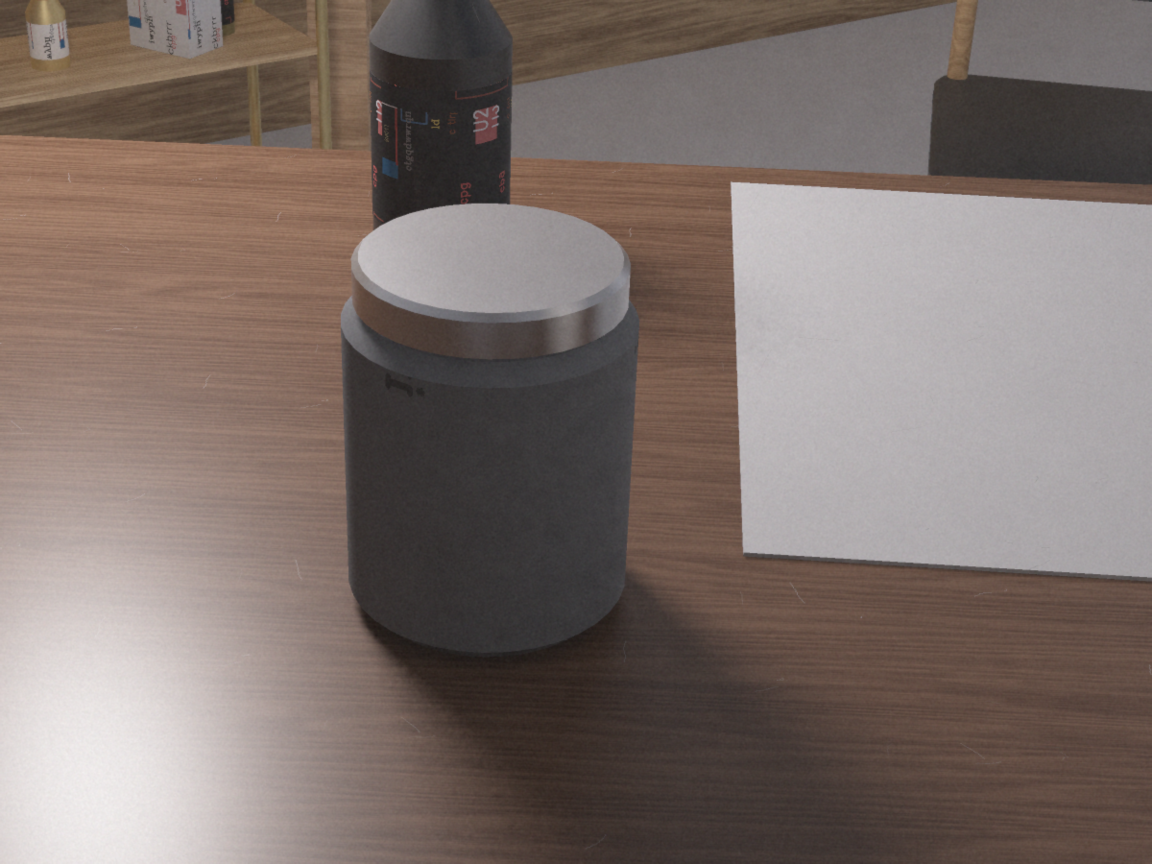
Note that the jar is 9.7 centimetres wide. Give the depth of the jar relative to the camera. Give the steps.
True size: about 9.7 cm (given)
Edge pixels: (344, 430), (633, 430)
Size in the image = 633 - 344 = 289 px
Focal length: about 1860 px
Depth = focal length * true size / size in the image = 1860 * 9.7 / 289 = 62.4 cm
